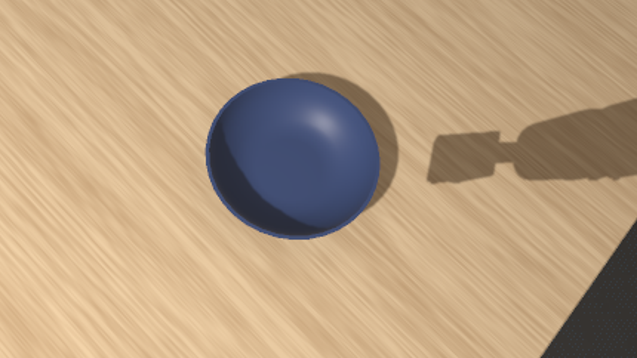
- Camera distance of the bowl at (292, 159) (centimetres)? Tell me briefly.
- Measured from the camera, the bowl at (292, 159) is 49.1 cm away.
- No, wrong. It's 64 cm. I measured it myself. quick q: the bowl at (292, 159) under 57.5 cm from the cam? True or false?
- False
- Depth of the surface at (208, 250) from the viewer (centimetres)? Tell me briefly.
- The distance between the lens and the surface at (208, 250) is 58.9 cm.
